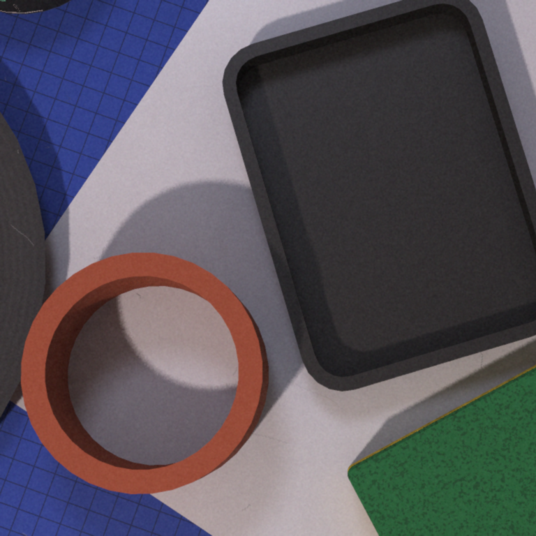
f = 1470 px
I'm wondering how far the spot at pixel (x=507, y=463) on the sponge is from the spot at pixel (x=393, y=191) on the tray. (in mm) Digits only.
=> 126
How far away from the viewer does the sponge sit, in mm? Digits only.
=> 592
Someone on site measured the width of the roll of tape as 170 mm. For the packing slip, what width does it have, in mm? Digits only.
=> 170
